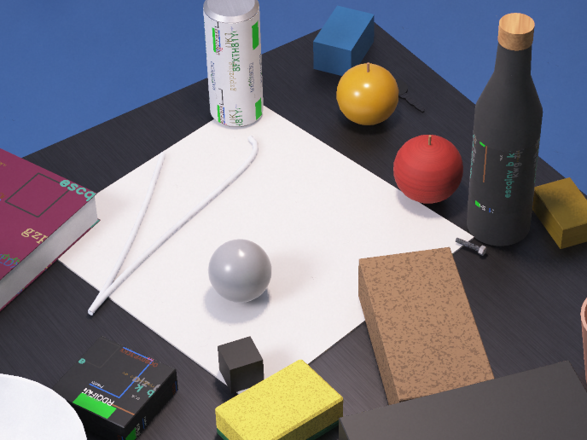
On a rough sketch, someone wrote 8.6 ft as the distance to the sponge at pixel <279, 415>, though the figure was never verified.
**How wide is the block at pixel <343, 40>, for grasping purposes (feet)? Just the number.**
0.2

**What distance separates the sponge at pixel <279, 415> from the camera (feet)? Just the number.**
4.7

